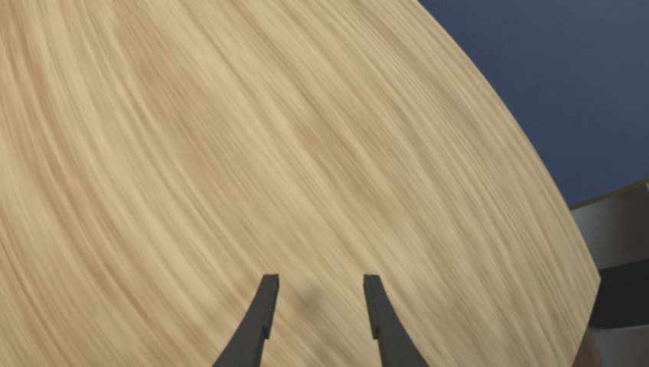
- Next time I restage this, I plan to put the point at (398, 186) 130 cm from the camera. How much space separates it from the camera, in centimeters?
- 17.9 cm
